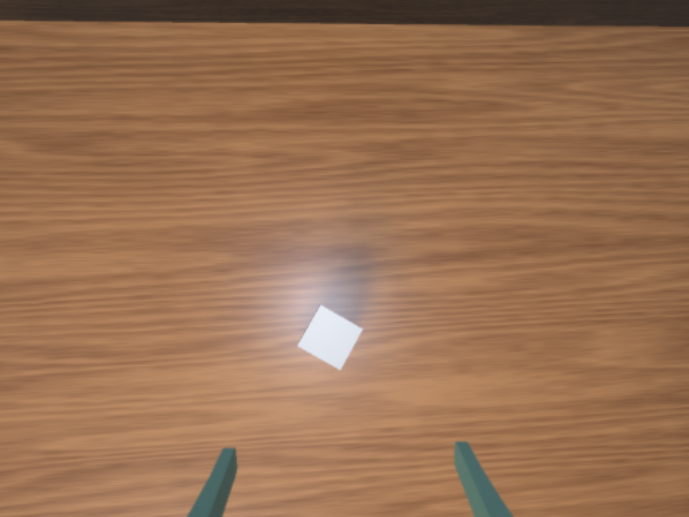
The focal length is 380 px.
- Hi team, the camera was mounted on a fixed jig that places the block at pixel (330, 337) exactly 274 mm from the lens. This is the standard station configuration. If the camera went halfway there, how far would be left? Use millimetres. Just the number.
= 137
